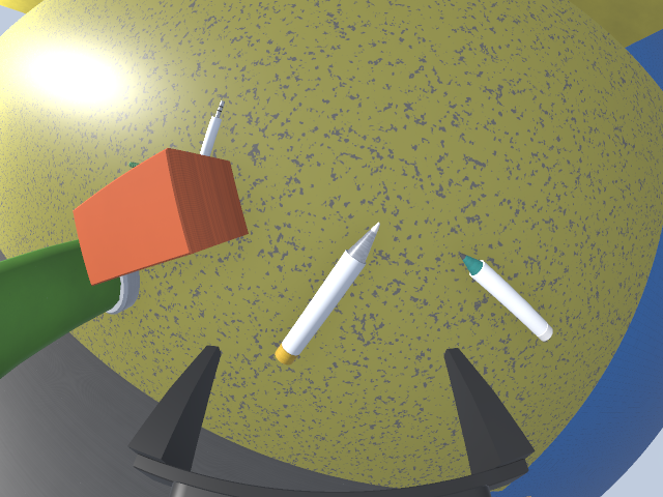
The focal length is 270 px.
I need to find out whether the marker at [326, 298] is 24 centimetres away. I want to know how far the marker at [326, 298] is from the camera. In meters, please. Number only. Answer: 0.179
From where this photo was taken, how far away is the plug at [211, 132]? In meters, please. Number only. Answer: 0.175
